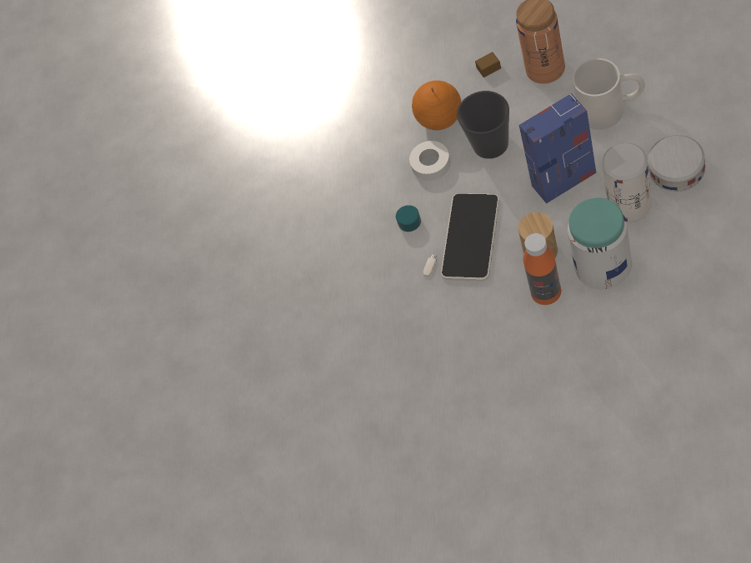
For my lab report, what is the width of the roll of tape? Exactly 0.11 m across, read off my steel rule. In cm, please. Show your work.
Actual span = 11.0 cm (given)
Answer: 11.0 cm
